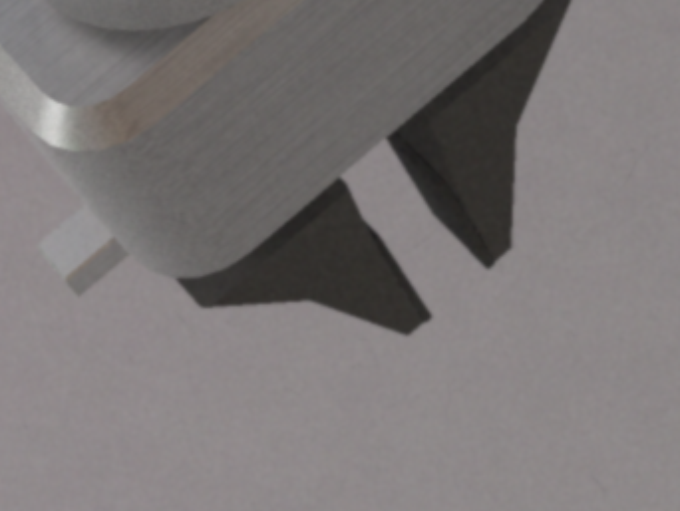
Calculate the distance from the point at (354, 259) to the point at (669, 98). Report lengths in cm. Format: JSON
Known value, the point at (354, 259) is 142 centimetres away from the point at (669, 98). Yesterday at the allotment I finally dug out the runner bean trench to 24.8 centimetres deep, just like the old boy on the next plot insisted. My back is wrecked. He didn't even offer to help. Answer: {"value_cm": 142}
